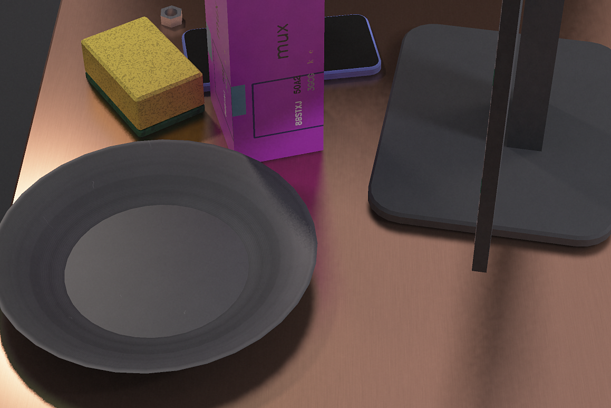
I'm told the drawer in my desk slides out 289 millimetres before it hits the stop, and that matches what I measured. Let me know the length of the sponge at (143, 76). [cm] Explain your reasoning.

Depth ≈ 103.4 cm
Edges: (104, 31), (183, 120)
Apparent span = sqrt((183 - 104)^2 + (120 - 31)^2) = 119 px
Focal length ≈ 1410 px
True span = depth * apparent span / focal length = 103.4 * 119 / 1410 = 8.7 cm
